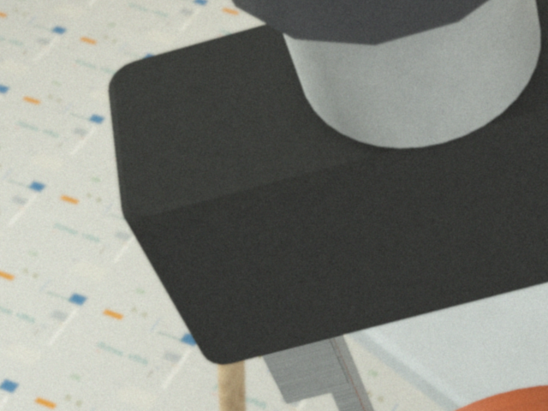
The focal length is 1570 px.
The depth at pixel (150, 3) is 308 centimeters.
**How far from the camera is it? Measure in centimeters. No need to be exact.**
308 centimeters

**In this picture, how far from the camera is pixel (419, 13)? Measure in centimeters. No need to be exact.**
~32 centimeters

